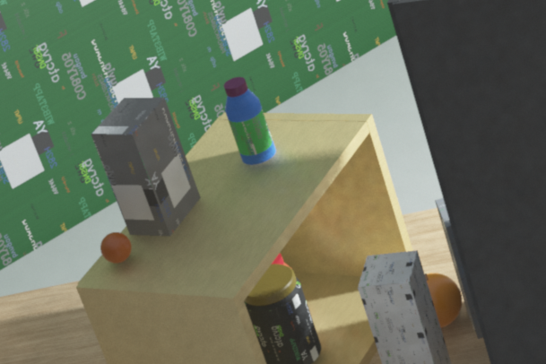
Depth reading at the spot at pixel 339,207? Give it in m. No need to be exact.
2.8 m.
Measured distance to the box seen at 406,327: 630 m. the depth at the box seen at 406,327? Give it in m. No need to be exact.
About 2.5 m, going by the photo. Is 630 m a typo?
